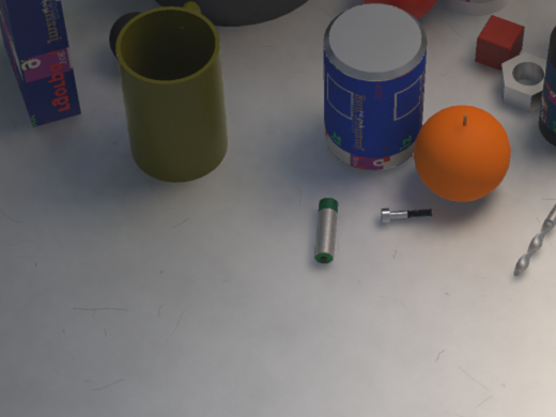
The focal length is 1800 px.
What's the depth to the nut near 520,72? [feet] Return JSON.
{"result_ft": 4.6}
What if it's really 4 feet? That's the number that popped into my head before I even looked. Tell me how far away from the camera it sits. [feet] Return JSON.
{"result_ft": 4.6}
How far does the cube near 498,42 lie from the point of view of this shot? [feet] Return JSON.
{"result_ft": 4.6}
